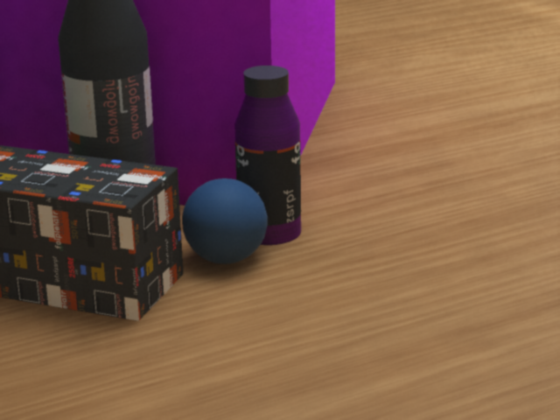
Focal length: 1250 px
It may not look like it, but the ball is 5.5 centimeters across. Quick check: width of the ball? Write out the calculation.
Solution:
Physical size ≈ 5.5 cm (from the question)
No estimate is needed, so the answer is 5.5 cm.
